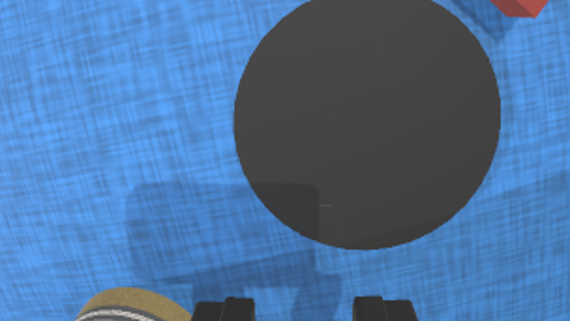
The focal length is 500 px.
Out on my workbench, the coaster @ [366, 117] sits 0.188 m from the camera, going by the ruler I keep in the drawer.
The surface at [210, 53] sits 0.187 m from the camera.
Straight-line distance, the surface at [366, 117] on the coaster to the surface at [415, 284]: 0.082 m.
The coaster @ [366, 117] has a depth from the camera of 0.188 m.
